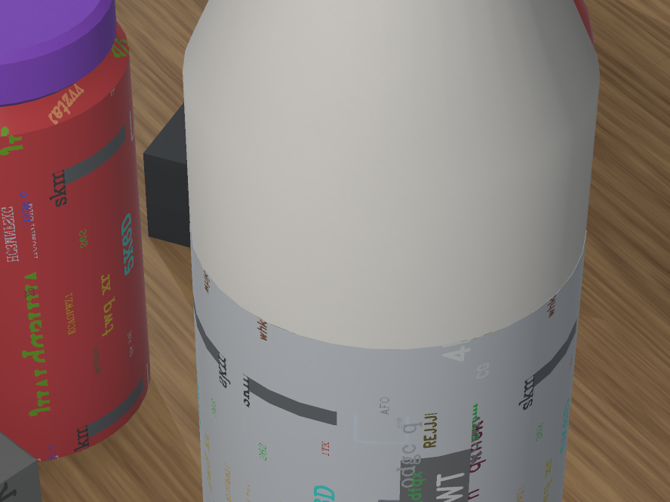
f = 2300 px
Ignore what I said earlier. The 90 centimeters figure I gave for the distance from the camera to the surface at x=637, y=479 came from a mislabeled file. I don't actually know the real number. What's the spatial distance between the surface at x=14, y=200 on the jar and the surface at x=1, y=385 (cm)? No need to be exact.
6 centimeters
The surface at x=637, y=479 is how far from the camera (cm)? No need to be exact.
60 centimeters
